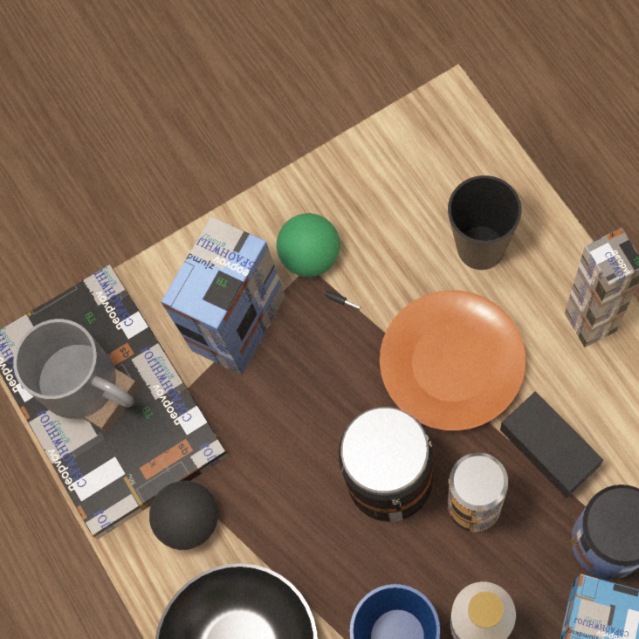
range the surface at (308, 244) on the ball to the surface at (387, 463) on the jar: 0.27 meters
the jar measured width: 0.08 meters
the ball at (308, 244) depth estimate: 1.3 meters
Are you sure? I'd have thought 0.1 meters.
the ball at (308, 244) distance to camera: 1.3 meters
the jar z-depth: 1.14 meters
